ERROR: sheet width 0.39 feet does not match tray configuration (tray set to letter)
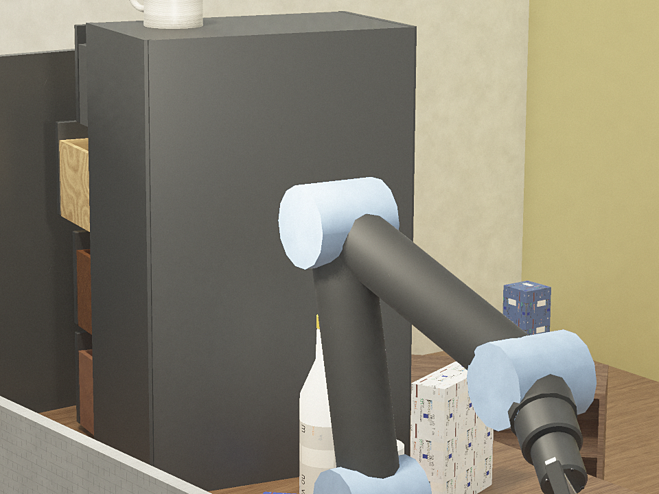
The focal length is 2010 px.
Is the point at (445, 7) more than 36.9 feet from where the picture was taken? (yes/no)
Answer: no
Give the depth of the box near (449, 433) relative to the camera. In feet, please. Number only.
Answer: 9.5
